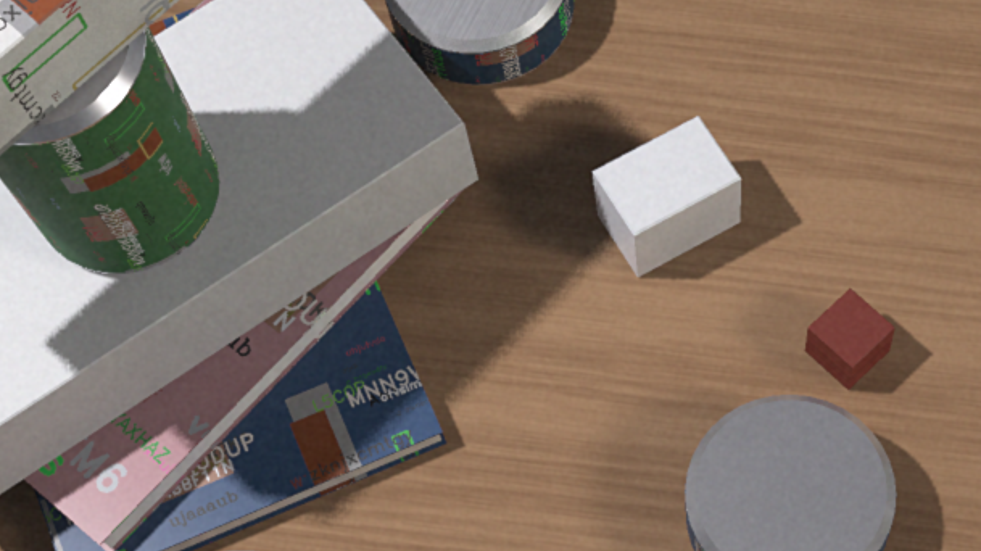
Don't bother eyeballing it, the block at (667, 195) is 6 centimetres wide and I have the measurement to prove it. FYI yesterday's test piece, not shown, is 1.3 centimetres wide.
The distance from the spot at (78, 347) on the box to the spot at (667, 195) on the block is 25.1 centimetres.
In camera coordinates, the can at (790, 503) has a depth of 74.3 centimetres.
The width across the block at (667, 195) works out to 6 centimetres.
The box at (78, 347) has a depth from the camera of 72.4 centimetres.
